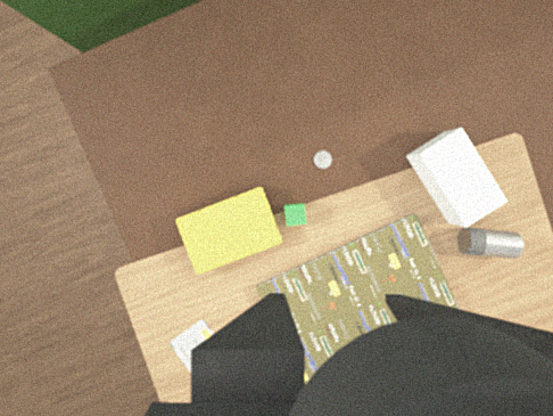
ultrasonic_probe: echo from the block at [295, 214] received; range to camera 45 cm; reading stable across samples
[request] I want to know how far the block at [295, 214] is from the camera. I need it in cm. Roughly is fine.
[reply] 45 cm.
